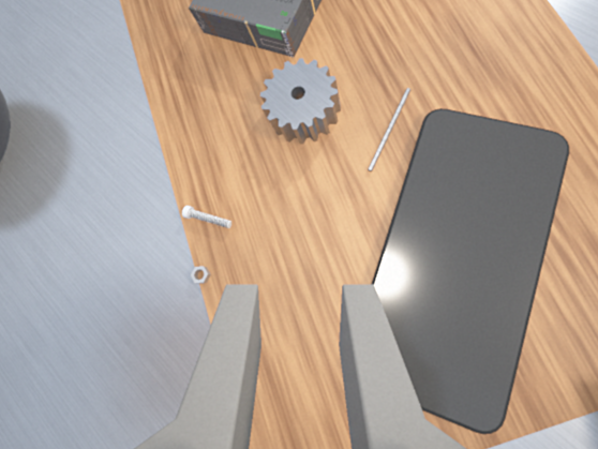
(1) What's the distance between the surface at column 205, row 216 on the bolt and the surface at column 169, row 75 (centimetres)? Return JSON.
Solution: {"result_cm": 11}
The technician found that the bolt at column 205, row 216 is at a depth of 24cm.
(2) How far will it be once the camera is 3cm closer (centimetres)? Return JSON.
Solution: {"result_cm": 21}
